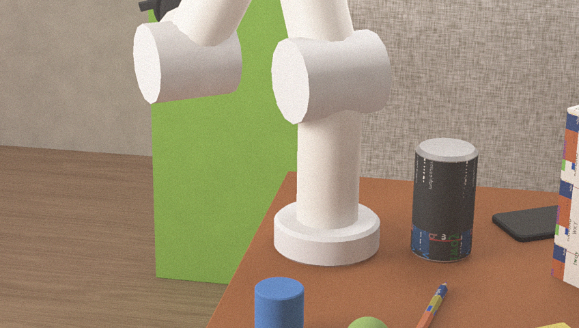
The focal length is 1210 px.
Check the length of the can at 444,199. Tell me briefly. About 13 centimeters, I think.
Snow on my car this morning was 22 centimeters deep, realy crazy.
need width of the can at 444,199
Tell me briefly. Probably around 6 centimeters.
